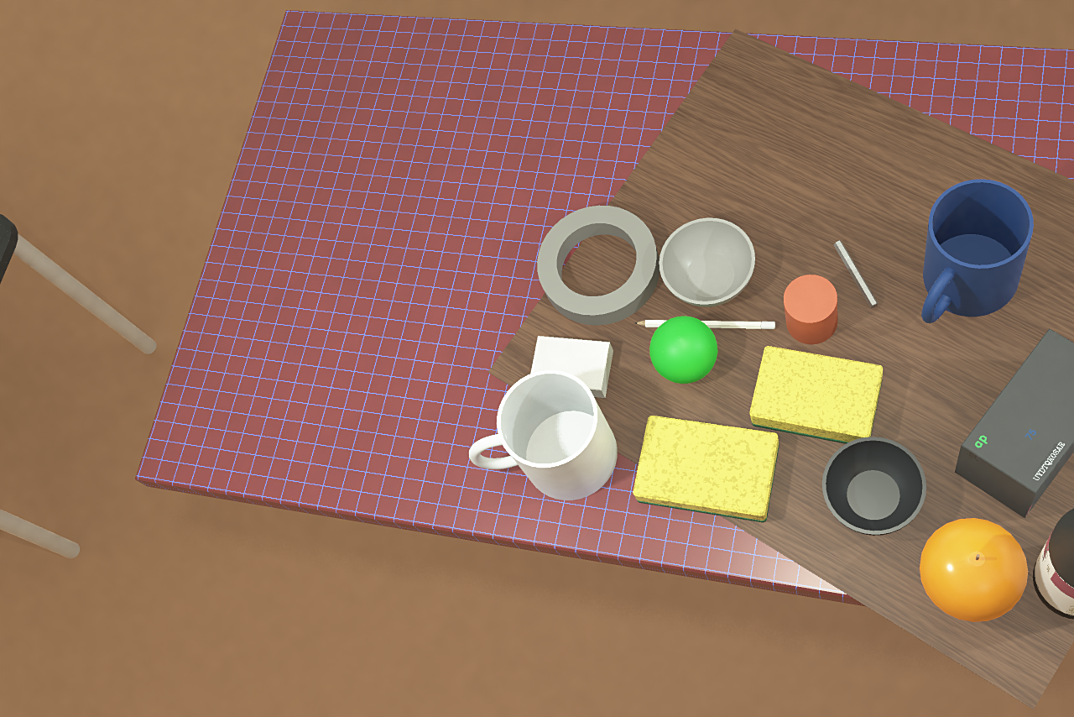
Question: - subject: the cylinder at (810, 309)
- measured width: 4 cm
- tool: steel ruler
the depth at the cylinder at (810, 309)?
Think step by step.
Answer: Physical size = 4.0 cm (as stated)
Opposite edges: (785, 310), (837, 308)
Apparent size = √((837 - 785)² + (310 - 308)²) = 52 px
Focal length ≈ 1320 px
Depth = focal length × physical size / apparent size = 1320 × 4.0 / 52 = 101.5 cm
